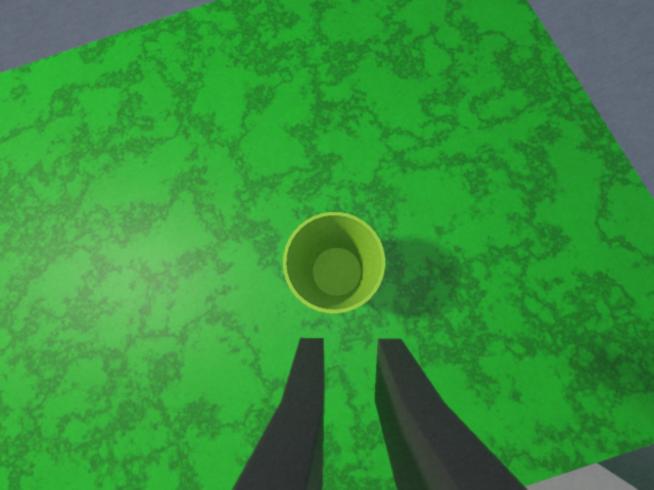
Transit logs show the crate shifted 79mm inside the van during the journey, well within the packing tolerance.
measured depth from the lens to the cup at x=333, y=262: 324mm.
